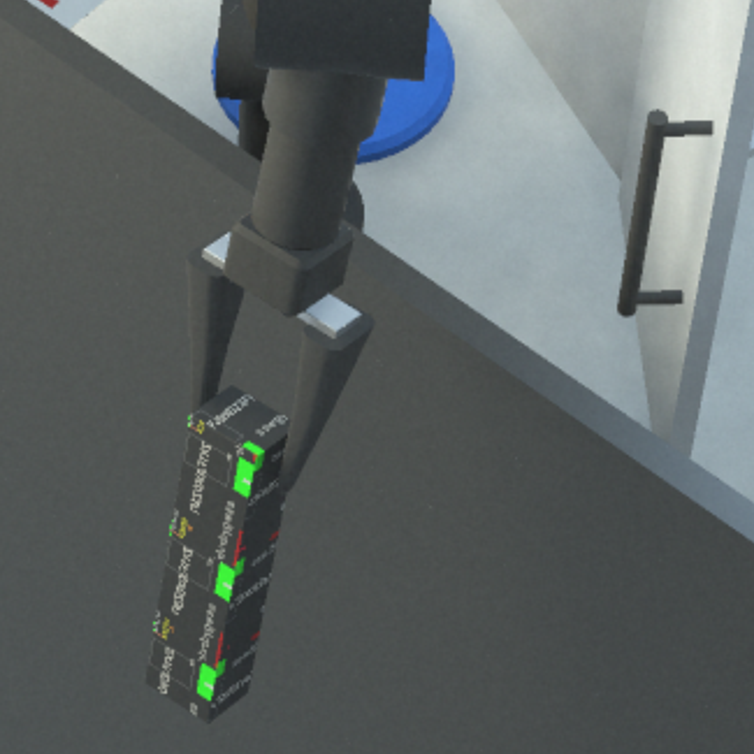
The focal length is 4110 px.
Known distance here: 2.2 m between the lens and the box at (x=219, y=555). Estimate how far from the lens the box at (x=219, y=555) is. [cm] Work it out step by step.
Depth = 220.0 cm (given)
There's nothing to calculate: the depth is 220.0 cm.
